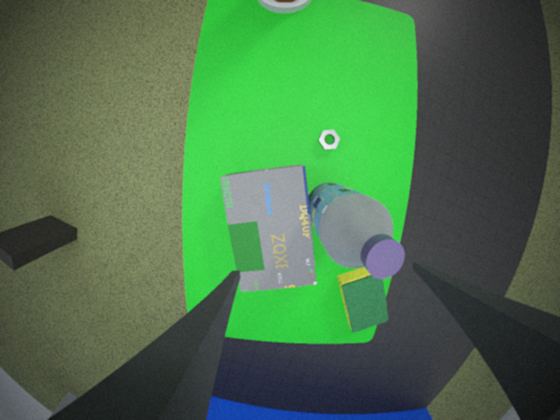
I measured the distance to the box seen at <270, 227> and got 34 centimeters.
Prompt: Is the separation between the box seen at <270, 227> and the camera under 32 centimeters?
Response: no

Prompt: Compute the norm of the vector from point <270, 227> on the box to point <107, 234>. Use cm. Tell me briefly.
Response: 136.3 centimeters

